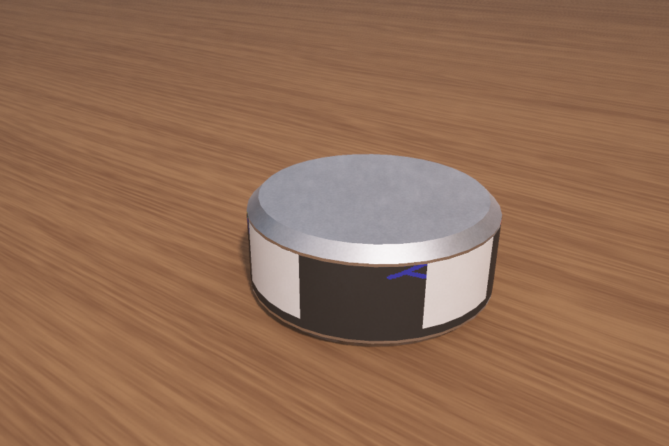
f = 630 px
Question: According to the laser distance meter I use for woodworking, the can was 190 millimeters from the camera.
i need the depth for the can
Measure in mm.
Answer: 190 millimeters

